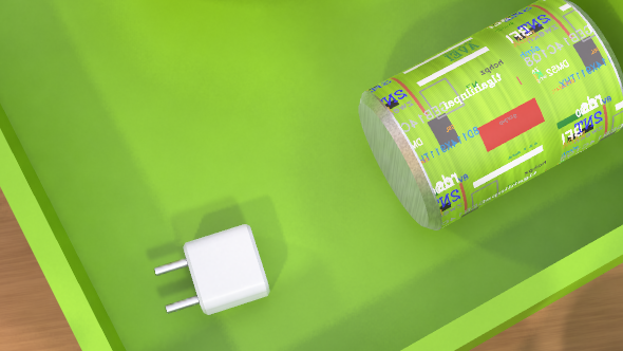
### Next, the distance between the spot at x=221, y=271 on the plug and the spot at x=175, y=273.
0.035 meters

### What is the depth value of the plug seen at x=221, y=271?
0.58 meters

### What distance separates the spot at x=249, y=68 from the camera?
0.633 meters

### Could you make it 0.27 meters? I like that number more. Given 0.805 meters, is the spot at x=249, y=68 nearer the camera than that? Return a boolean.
true

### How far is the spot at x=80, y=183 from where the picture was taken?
0.618 meters

